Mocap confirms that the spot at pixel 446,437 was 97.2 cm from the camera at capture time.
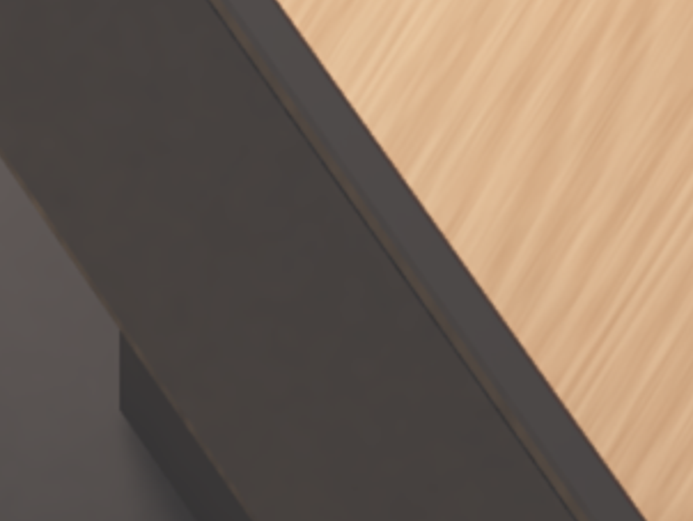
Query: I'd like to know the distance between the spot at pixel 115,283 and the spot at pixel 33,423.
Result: It comes to 14.9 cm.
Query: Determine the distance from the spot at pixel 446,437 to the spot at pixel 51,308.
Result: I get 35.2 cm.
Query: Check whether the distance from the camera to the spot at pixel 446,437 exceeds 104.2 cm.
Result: nope
